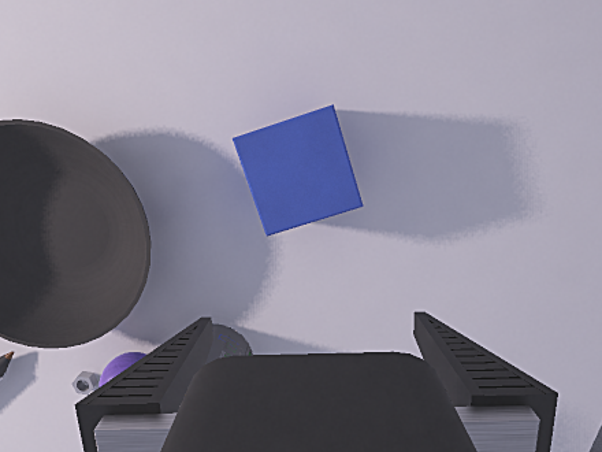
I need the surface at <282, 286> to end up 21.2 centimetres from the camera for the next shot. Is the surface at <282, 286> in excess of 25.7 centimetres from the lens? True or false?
True
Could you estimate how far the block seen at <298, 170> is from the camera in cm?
Approximately 26.4 centimetres
